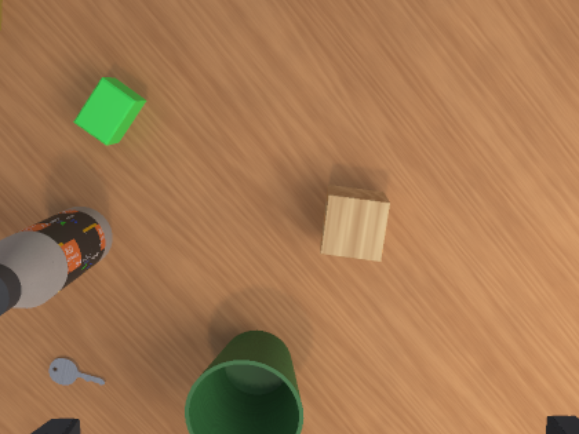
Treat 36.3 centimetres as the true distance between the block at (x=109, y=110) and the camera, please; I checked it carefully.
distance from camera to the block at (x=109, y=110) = 36.3 centimetres
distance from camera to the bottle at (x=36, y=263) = 31.6 centimetres
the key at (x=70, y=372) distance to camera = 43.2 centimetres
